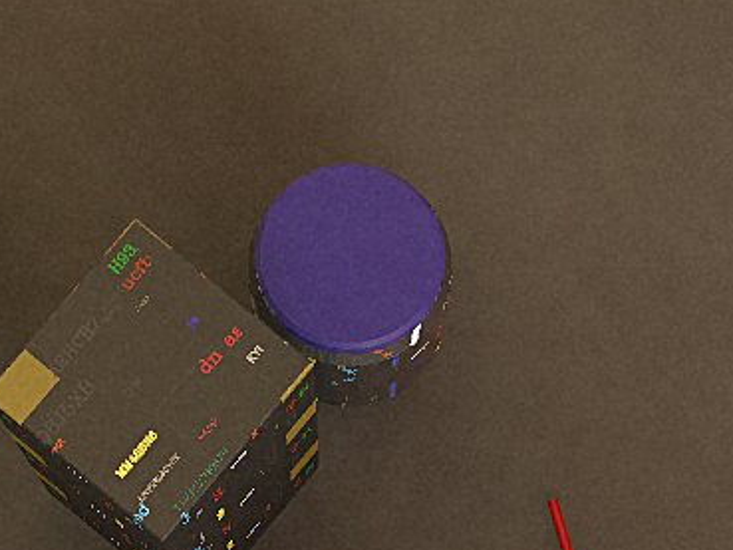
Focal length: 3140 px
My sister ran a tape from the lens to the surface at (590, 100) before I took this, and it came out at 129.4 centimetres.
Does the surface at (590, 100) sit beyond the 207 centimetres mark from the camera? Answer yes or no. no
